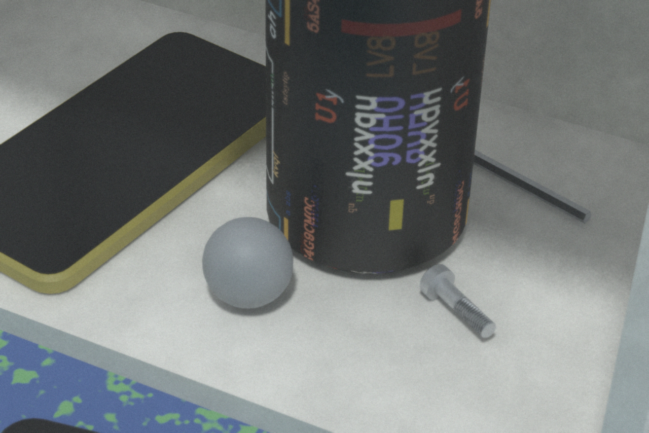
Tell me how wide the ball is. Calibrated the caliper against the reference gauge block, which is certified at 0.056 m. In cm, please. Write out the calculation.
Depth ≈ 46.8 cm
Opposite edges: (215, 294), (280, 230)
Size in pixels = √((280 - 215)² + (294 - 230)²) = 91 px
Focal length ≈ 1490 px
Physical size = depth · size in pixels / focal length = 46.8 · 91 / 1490 = 2.9 cm
